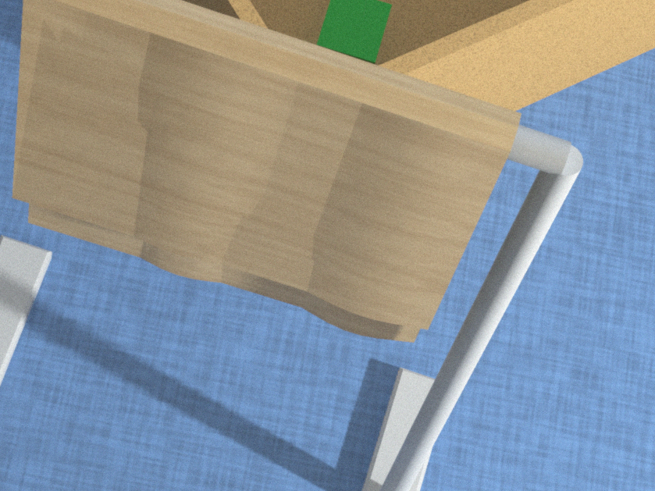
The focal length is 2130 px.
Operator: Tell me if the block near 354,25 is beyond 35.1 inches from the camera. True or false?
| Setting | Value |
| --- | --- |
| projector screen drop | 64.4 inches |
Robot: true
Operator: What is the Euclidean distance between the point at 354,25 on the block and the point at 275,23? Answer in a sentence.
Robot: Going straight from the point at 354,25 on the block to the point at 275,23 covers 2 inches.
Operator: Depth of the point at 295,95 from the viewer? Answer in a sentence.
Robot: In camera coordinates, the point at 295,95 has a depth of 31.9 inches.
